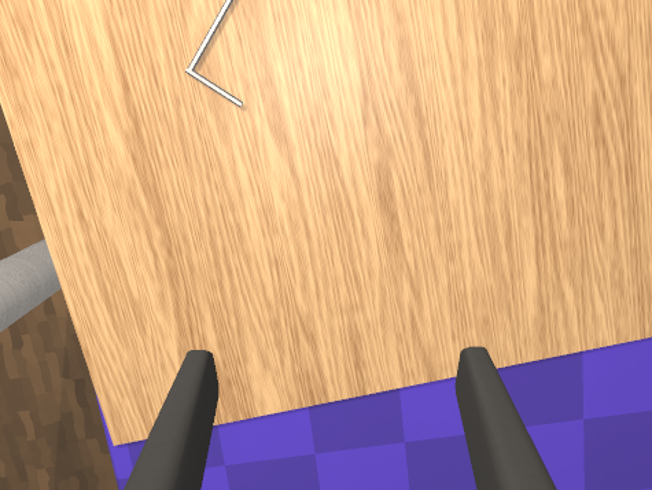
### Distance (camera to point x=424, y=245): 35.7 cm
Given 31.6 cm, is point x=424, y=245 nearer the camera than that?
no

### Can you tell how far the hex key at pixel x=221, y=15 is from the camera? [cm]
32

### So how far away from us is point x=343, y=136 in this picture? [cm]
34

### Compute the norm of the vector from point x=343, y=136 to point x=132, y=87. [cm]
12.5

